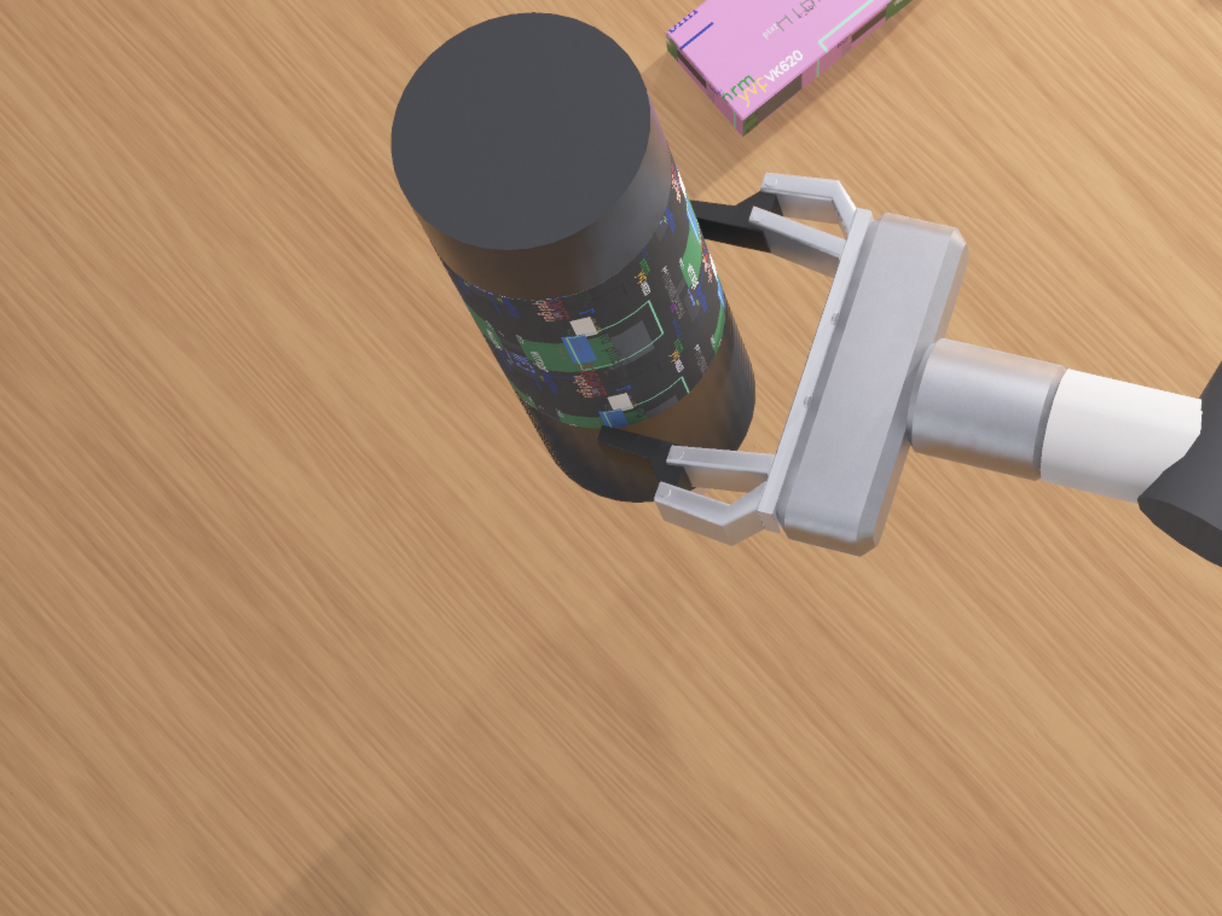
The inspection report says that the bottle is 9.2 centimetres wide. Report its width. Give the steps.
Actual size ≈ 9.2 cm, as given
No estimate is needed, so the answer is 9.2 cm.
